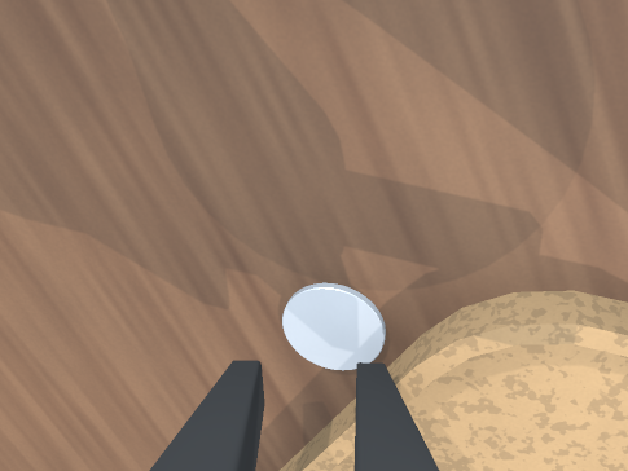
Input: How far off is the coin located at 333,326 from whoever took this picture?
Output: Close to 15.3 centimetres.
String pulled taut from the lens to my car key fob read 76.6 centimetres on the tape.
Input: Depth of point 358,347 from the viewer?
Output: About 15.4 centimetres from the camera.
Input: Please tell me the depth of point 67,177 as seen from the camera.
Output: It's roughly 15.3 centimetres from the lens.
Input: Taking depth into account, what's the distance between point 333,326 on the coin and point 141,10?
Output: Straight line: 7.3 centimetres.
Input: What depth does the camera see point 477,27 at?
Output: Its depth is about 11.3 centimetres.
